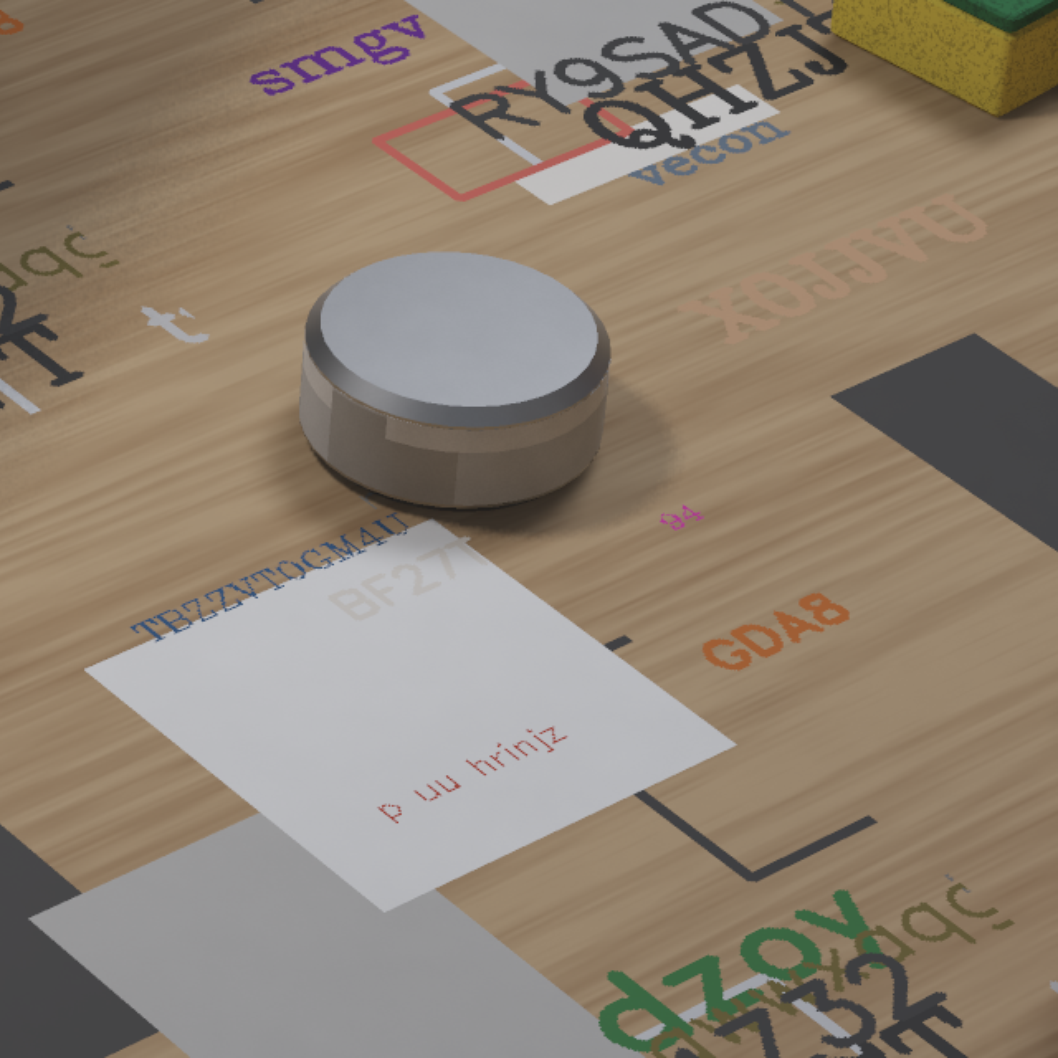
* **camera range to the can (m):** 1.7
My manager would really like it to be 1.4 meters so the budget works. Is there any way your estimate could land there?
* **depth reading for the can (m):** 1.7
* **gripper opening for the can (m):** 0.08
